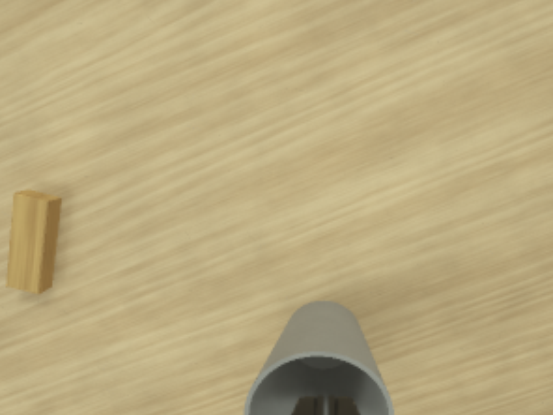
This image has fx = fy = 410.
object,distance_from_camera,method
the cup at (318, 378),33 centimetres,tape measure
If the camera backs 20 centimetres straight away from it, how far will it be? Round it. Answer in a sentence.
Going by the figure you gave, it's 53 centimetres.
